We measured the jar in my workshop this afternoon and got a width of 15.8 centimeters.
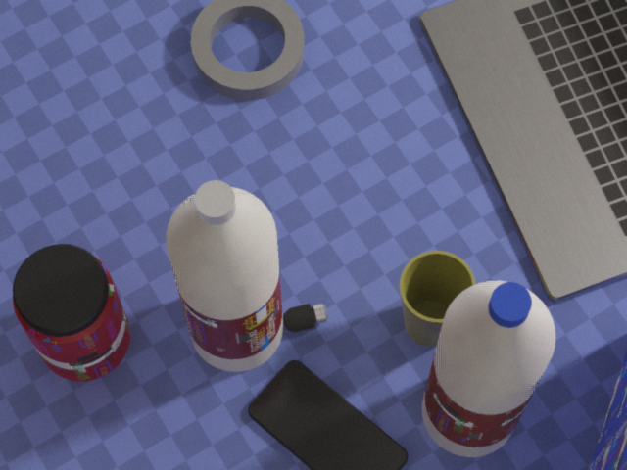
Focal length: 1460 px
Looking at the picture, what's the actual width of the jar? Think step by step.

Actual size: about 15.8 cm (your figure)
There's nothing to calculate: the width is 15.8 cm.
